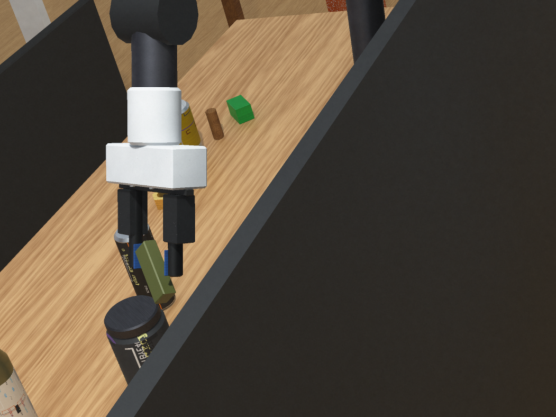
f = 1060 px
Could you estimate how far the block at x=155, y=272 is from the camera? 102.3 cm.
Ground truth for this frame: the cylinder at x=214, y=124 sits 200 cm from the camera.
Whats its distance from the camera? 200 cm.
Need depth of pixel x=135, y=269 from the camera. 154 cm.
